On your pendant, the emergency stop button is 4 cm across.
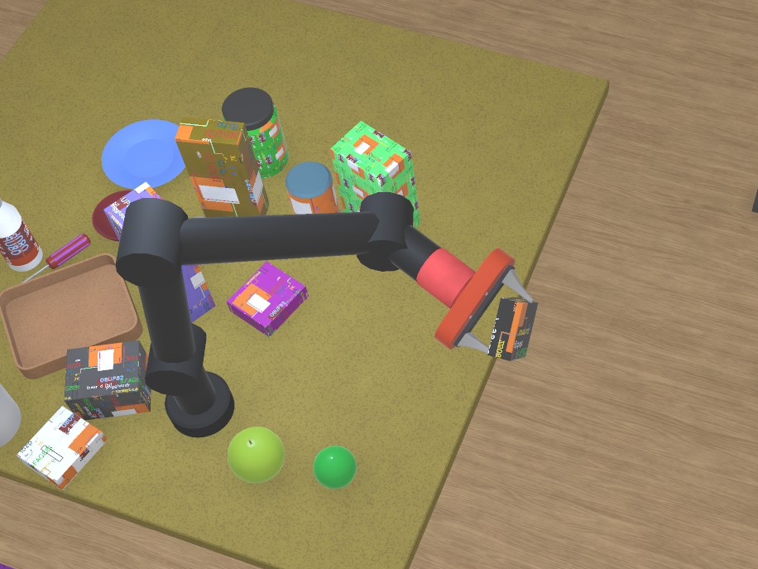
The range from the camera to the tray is 171 cm.
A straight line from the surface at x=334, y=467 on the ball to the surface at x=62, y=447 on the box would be 37 cm long.
